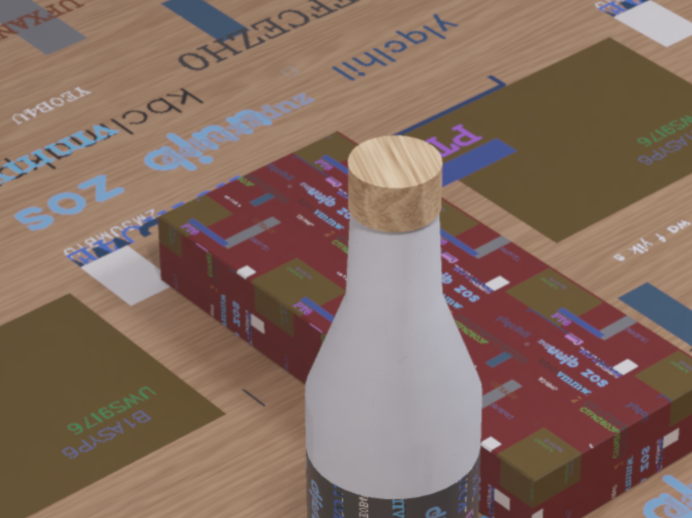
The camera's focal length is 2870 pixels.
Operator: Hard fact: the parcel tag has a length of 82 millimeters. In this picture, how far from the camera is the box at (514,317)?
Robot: Its depth is about 1174 millimeters.
